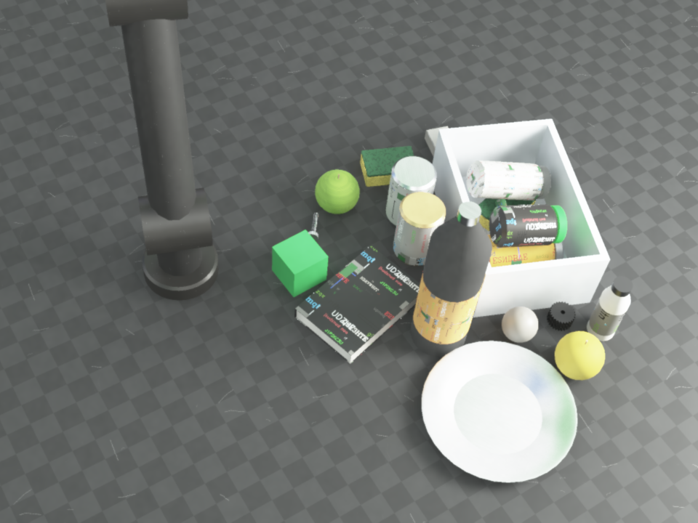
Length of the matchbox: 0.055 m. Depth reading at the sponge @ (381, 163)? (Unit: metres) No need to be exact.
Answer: 1.7 m
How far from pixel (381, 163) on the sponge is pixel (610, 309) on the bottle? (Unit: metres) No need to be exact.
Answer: 0.5 m
